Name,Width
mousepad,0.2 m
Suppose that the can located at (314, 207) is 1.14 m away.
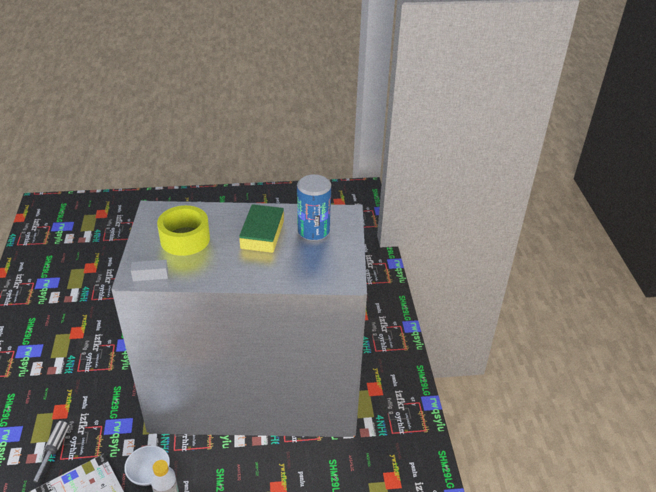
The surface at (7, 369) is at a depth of 1.44 m.
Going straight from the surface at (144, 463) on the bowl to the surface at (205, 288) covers 0.4 m.
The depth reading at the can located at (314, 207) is 1.14 m.
